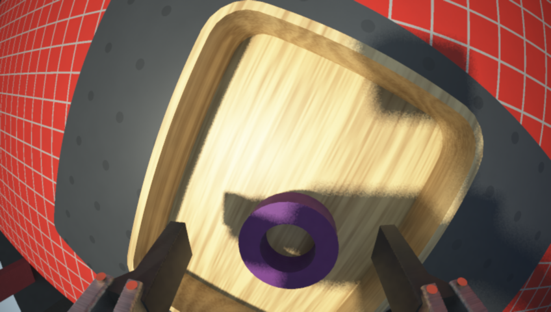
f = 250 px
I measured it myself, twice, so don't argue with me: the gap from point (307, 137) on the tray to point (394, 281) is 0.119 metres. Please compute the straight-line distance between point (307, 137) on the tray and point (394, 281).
It's 0.119 metres, as stated.
